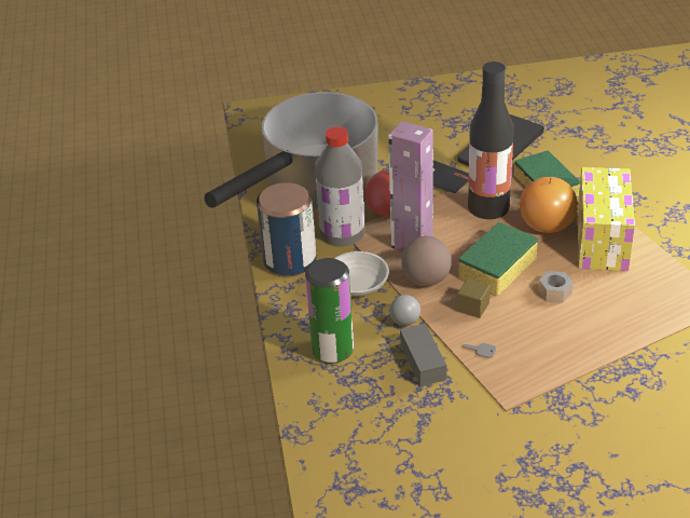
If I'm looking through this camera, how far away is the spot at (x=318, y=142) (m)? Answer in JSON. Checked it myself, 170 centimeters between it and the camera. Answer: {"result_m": 1.7}
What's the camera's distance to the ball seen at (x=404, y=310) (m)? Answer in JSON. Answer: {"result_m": 1.38}
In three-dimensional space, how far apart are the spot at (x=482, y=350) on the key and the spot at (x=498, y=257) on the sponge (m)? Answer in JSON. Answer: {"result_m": 0.14}
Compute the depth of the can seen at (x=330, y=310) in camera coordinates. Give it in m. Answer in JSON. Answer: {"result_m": 1.31}
